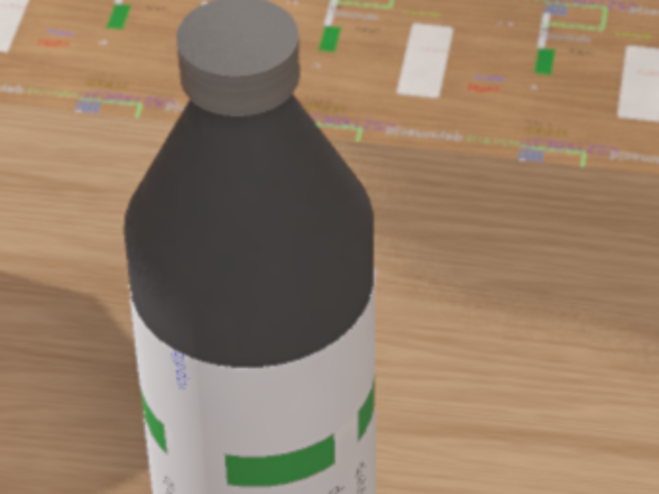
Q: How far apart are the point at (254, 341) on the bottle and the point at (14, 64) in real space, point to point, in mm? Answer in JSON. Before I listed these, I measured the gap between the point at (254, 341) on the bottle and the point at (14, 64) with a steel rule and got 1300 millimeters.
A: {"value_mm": 1300}
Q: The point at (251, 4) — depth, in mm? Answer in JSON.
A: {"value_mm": 594}
